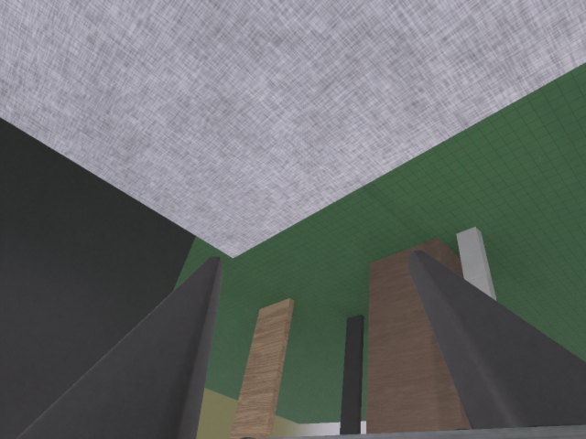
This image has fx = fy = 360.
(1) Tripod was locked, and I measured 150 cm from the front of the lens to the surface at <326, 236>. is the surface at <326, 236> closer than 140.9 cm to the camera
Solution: No.
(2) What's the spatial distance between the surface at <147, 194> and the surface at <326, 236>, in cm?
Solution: The surface at <147, 194> and the surface at <326, 236> are 113.7 cm apart.
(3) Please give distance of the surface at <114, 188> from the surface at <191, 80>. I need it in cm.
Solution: Going straight from the surface at <114, 188> to the surface at <191, 80> covers 40.4 cm.
